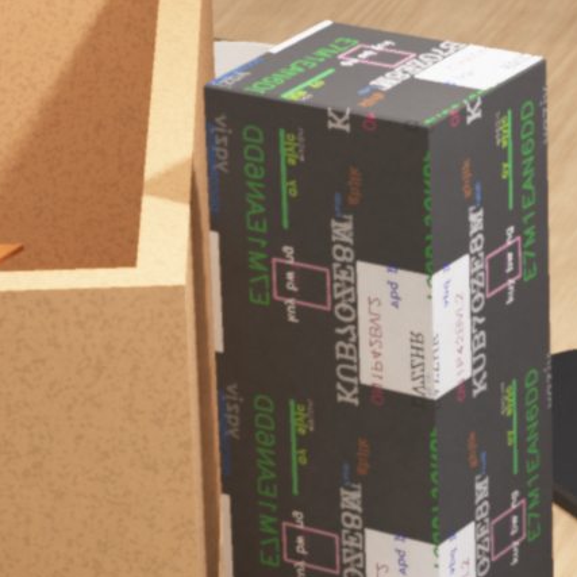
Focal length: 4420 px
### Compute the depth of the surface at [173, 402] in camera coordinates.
1.21 m.

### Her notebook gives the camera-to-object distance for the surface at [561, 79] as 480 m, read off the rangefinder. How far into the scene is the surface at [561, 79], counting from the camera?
480 m can't be right. It looks like about 1.87 m.

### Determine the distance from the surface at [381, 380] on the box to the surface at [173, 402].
0.06 m.

